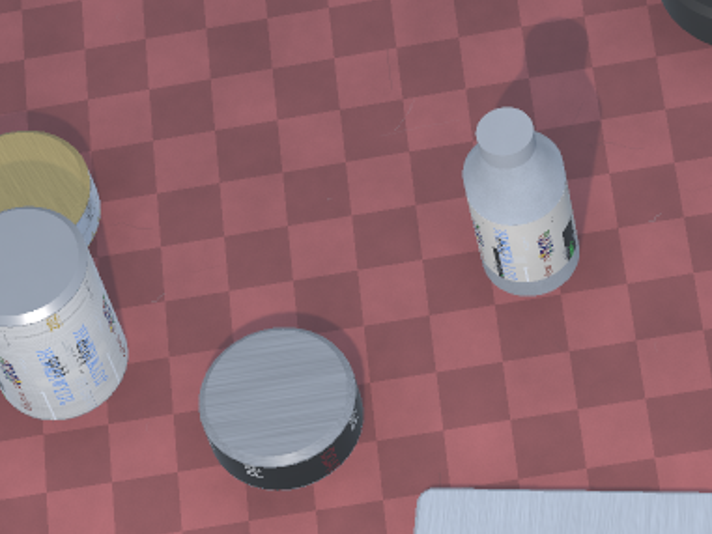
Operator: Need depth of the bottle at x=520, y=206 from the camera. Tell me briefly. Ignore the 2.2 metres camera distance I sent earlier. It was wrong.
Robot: Looks like 1.82 metres.
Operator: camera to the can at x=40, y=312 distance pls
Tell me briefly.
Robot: Its depth is about 1.8 metres.
